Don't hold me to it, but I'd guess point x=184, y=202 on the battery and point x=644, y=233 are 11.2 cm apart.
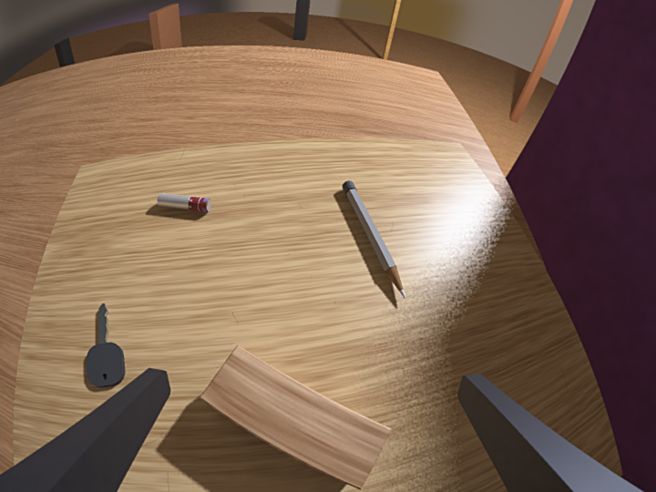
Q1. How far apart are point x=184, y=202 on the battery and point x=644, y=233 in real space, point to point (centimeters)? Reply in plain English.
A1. As the crow flies, point x=184, y=202 on the battery to point x=644, y=233 is 61 cm.

